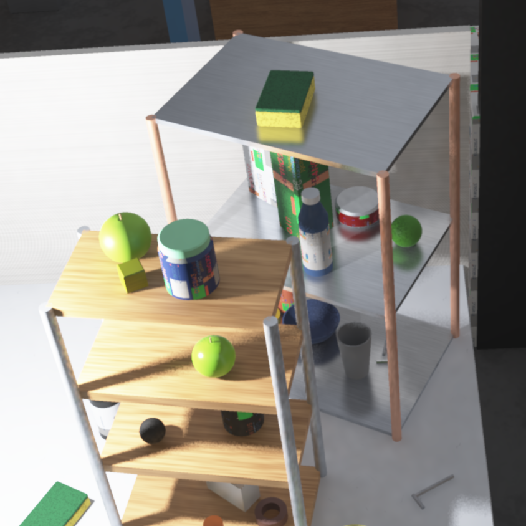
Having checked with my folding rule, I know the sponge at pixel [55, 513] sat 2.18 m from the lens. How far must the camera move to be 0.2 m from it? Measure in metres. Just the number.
1.98
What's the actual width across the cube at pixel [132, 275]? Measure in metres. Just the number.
0.04
